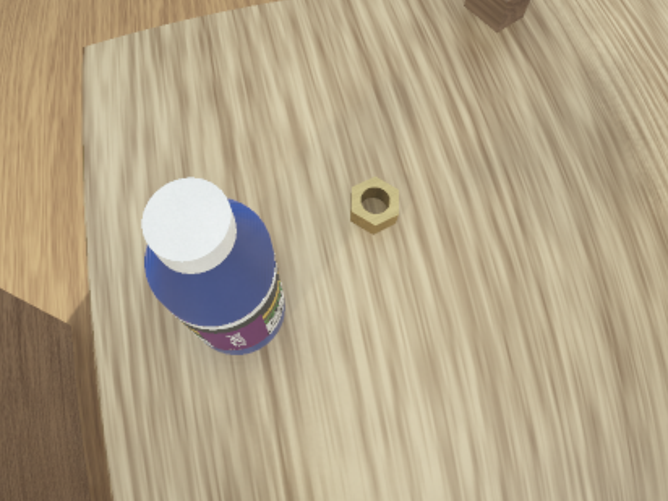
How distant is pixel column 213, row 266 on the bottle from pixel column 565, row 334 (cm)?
20.6 cm.

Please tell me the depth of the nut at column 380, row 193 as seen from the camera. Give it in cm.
30.1 cm.

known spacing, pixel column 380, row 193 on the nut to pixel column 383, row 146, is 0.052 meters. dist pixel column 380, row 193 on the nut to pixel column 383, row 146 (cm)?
5.2 cm.

